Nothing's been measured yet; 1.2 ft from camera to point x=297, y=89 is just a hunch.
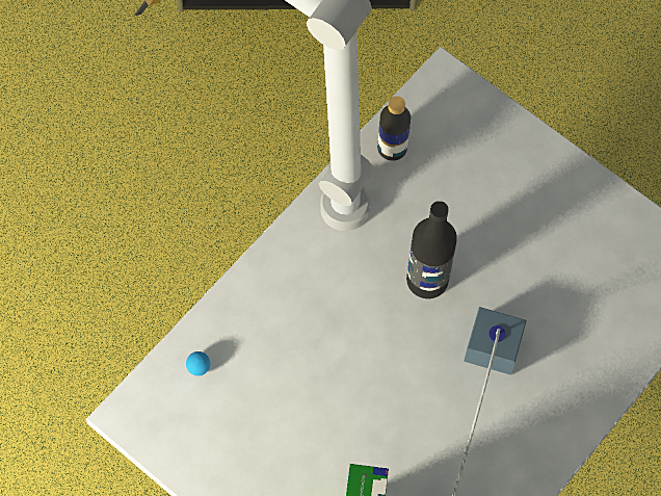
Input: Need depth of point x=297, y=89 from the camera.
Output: Close to 13.3 ft.
